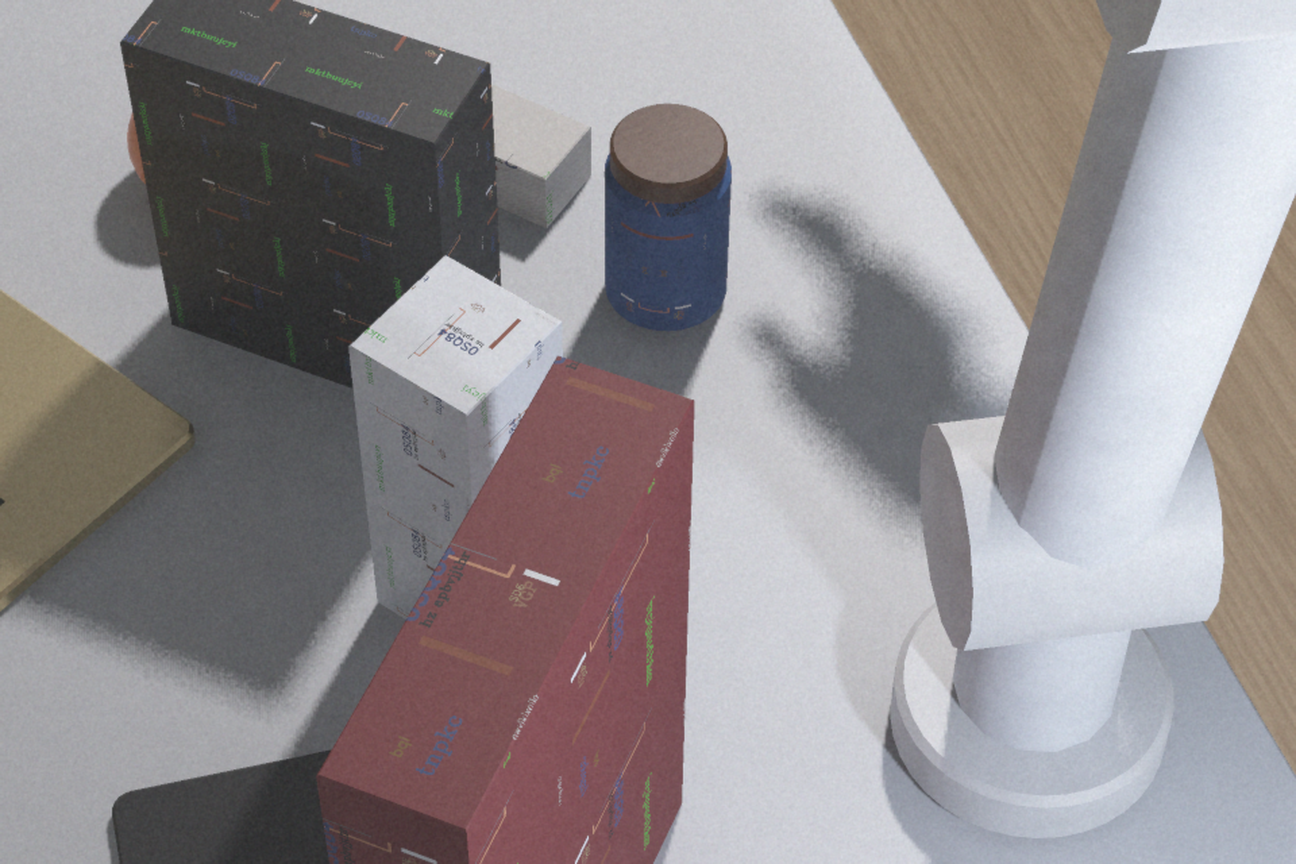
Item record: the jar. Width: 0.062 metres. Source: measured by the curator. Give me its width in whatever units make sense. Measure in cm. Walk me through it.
Physical span = 6.2 cm (from the question)
There's nothing to calculate: the width is 6.2 cm.
